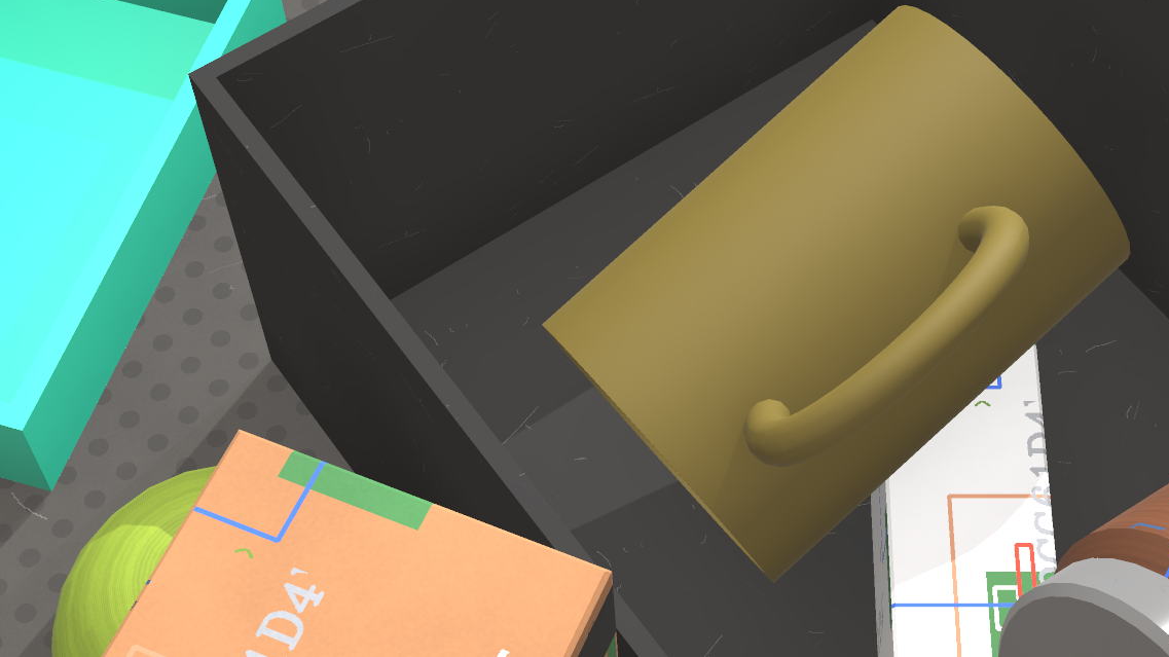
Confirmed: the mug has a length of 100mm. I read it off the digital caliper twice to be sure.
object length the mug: 100mm
